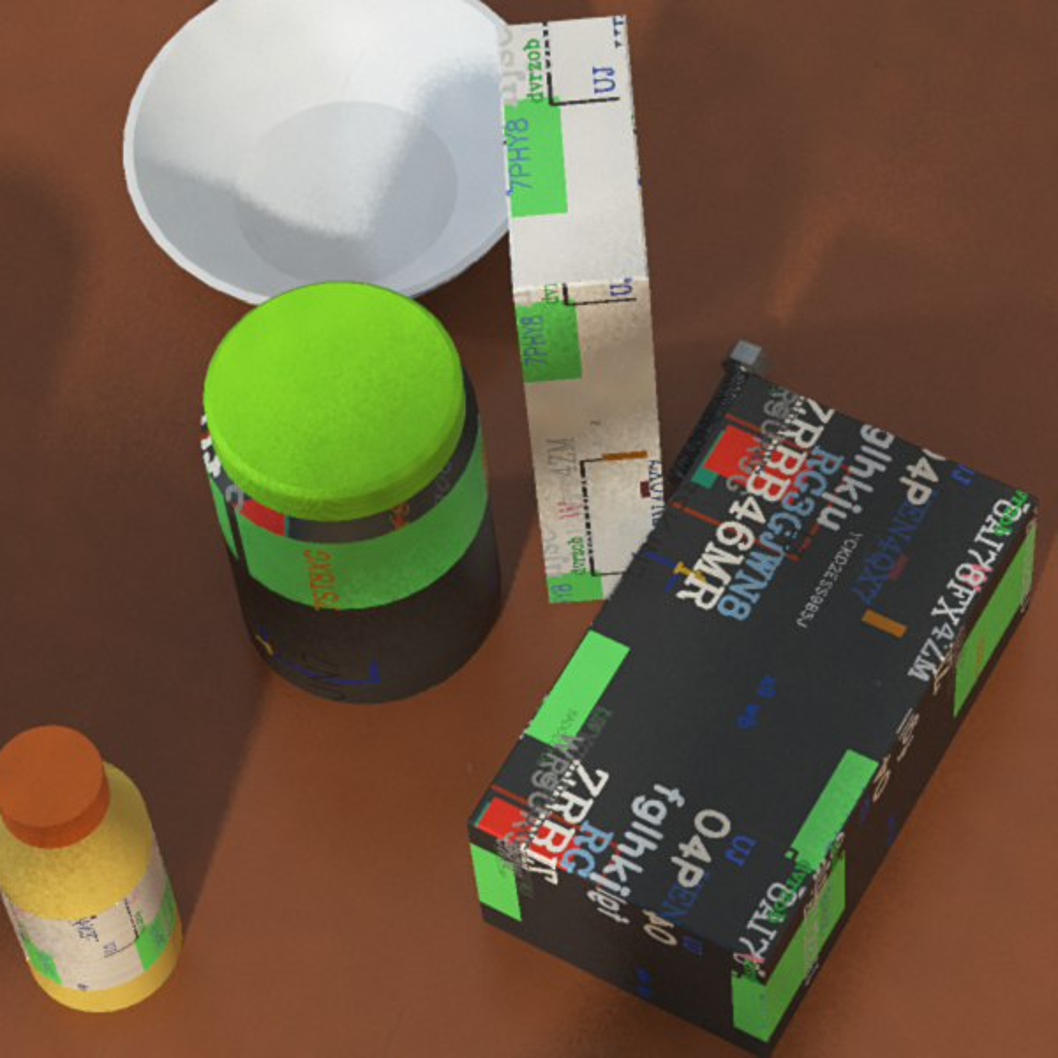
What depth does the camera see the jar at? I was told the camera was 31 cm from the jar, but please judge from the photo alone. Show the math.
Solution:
True size ≈ 7.5 cm
Edges: (219, 519), (486, 465)
Size in pixels = √((486 − 219)² + (519 − 465)²) = 272 px
Focal length ≈ 4140 px
Depth = focal length × true size ÷ size in pixels = 4140 × 7.5 ÷ 272 = 114.2 cm
